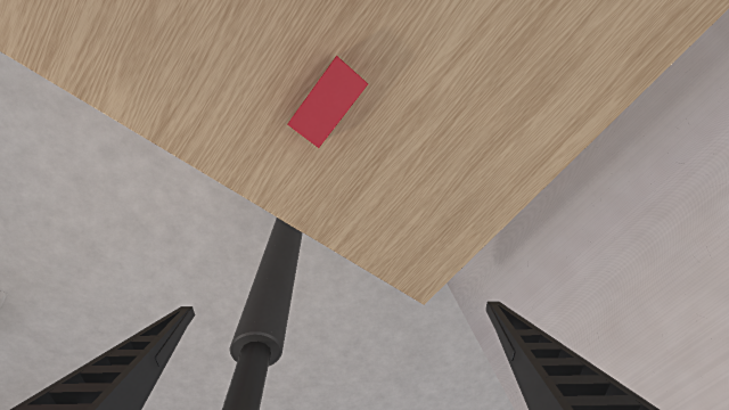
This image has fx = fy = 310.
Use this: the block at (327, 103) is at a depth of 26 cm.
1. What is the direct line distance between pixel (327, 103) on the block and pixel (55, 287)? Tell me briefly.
The Euclidean distance from pixel (327, 103) on the block to pixel (55, 287) measures 109.2 cm.
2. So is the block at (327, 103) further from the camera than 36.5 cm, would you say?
No.
